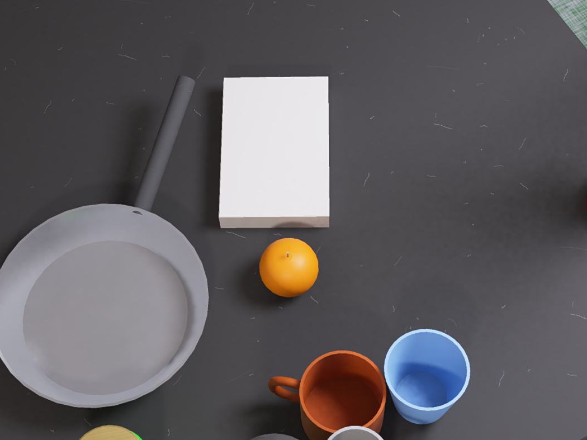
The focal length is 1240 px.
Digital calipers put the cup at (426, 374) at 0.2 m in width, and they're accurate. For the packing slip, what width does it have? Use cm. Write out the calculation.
Physical span ≈ 20.0 cm, as given
There's nothing to calculate: the width is 20.0 cm.
